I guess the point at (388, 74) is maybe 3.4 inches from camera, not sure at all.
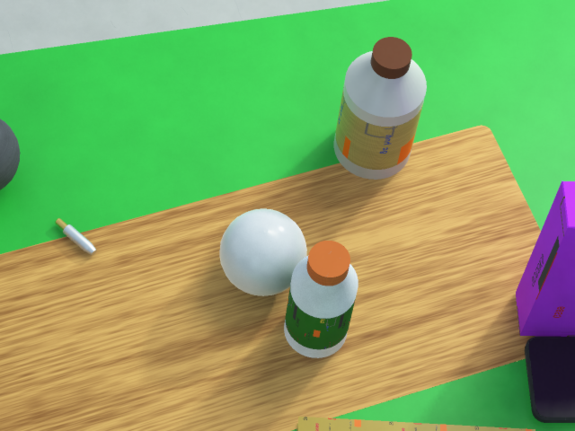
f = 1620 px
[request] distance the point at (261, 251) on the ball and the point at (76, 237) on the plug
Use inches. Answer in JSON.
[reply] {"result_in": 6.1}
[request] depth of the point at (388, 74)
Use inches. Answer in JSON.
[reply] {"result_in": 47.9}
